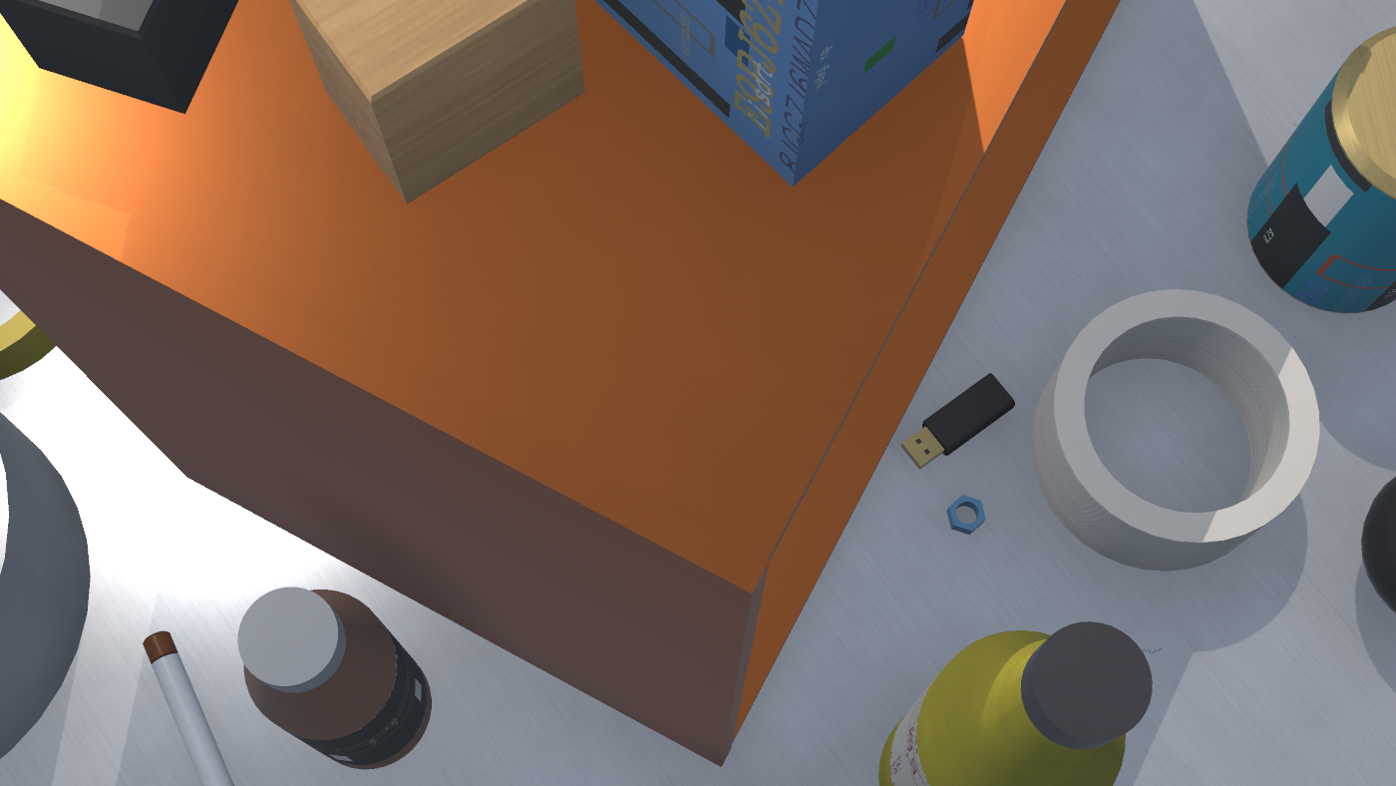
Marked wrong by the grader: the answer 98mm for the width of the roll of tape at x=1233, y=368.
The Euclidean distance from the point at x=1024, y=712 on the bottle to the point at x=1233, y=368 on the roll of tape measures 275mm.
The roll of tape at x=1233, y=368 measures 107mm across.
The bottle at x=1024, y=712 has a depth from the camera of 470mm.
